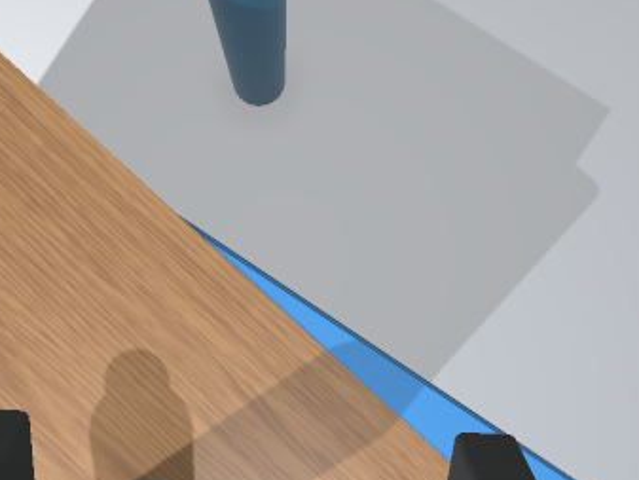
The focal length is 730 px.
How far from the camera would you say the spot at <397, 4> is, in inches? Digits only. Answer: 49.2
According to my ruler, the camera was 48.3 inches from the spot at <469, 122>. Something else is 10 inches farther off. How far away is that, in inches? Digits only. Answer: 58.3
